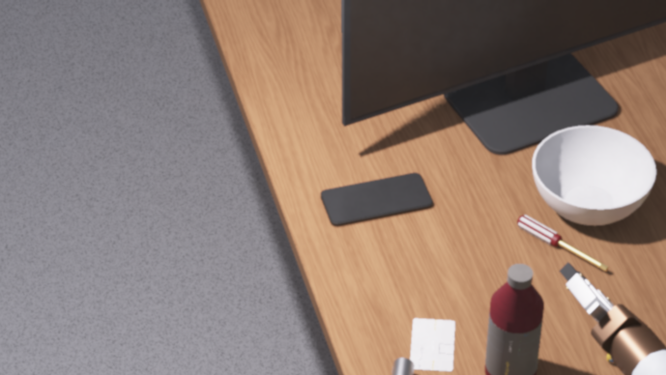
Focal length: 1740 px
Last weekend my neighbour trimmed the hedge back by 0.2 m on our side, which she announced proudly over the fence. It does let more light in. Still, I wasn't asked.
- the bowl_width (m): 0.16
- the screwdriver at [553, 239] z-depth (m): 2.33
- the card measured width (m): 0.05
